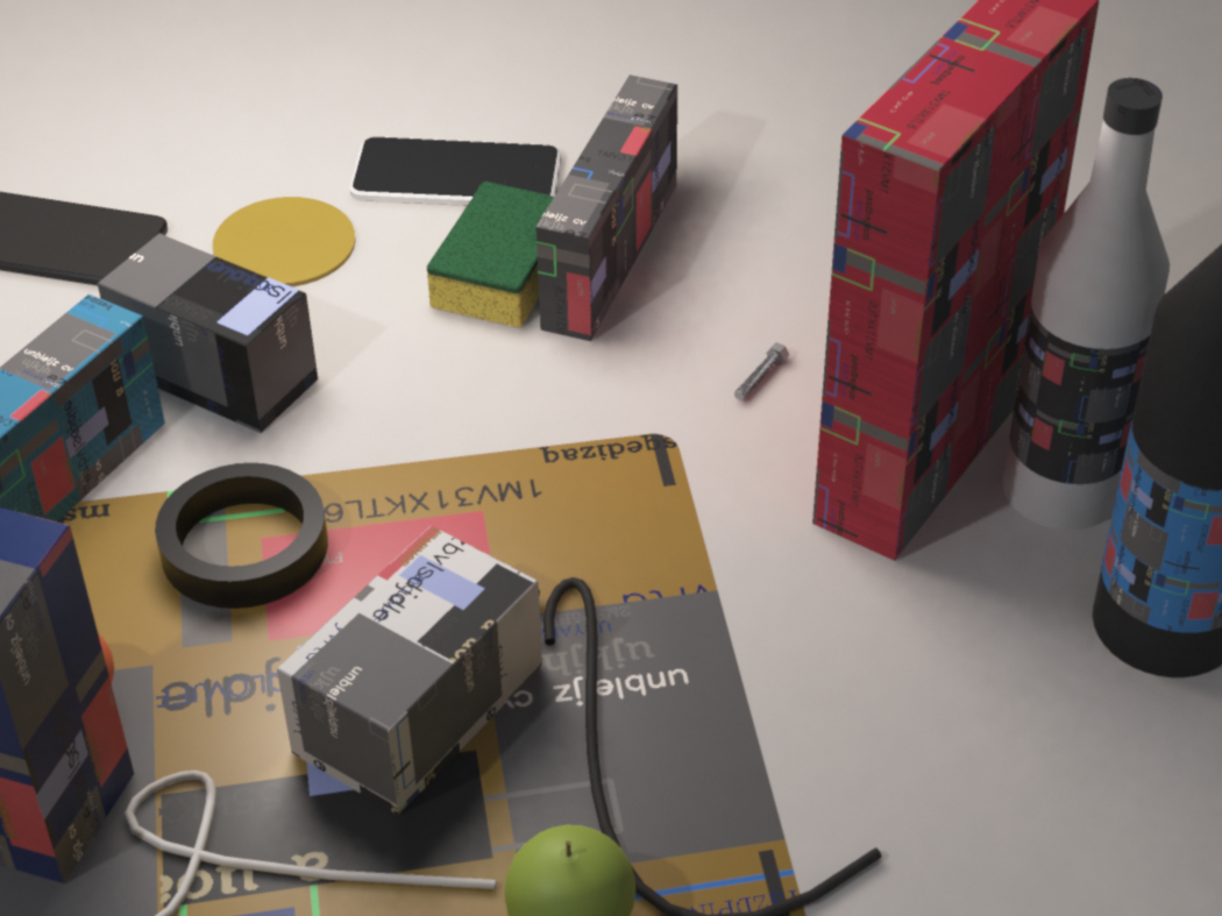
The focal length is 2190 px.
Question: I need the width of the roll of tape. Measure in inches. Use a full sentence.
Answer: In reality, the roll of tape is 3.9 inches wide.

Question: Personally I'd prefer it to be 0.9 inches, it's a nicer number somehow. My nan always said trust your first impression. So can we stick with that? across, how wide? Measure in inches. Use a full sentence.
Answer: The width across the roll of tape works out to 3.9 inches.

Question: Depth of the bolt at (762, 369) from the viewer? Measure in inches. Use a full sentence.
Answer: The depth of the bolt at (762, 369) is 57.3 inches.

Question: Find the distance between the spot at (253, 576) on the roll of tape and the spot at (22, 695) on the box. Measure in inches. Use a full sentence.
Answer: A straight line from the spot at (253, 576) on the roll of tape to the spot at (22, 695) on the box would be 9.2 inches long.

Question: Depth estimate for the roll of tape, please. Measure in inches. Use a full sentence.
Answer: The depth of the roll of tape is 50.6 inches.

